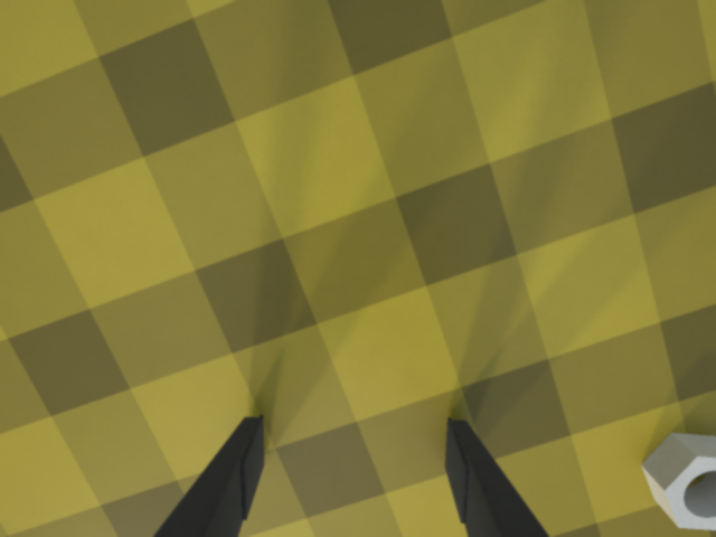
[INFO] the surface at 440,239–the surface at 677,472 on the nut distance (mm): 78
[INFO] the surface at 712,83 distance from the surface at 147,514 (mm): 169
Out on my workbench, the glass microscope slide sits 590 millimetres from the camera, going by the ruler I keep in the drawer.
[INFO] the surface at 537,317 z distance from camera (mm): 117
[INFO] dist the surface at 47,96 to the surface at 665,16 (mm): 131
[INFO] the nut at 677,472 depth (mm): 116
